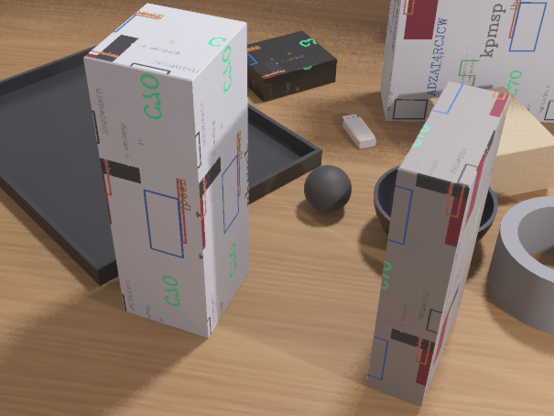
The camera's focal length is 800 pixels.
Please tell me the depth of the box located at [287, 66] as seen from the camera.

roughly 804 mm

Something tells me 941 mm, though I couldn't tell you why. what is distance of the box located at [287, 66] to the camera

roughly 804 mm

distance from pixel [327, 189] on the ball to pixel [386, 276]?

roughly 190 mm

